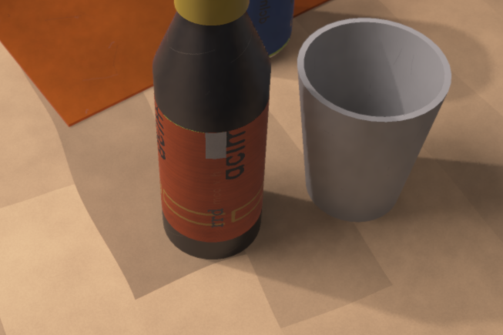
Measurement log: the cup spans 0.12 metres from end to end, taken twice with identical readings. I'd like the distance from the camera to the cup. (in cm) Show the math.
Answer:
Real size ~ 12.0 cm (your figure)
Opposite edges: (312, 201), (396, 22)
Size in pixels = sqrt((396 - 312)**2 + (201 - 22)**2) = 198 px
Focal length ~ 850 px
Depth = focal length * real size / size in pixels = 850 * 12.0 / 198 = 51.5 cm
